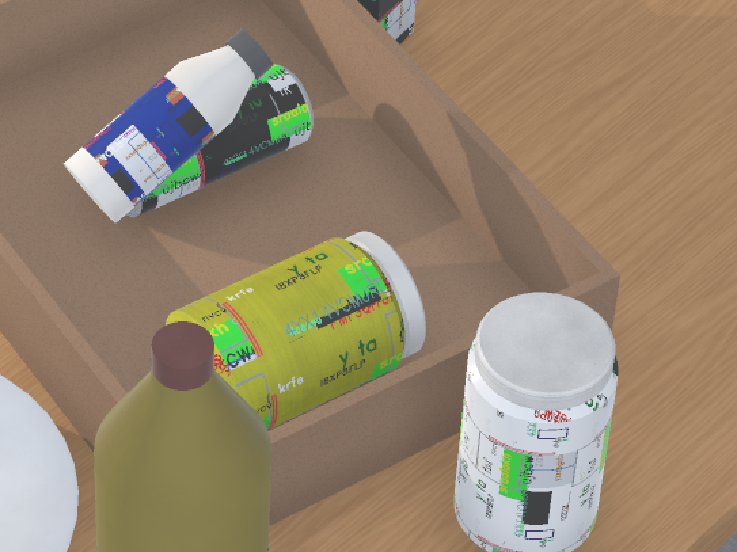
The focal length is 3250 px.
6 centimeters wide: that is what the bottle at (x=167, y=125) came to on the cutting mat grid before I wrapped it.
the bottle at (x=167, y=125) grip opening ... 6 centimeters
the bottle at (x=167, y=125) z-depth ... 251 centimeters
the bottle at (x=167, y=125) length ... 18 centimeters
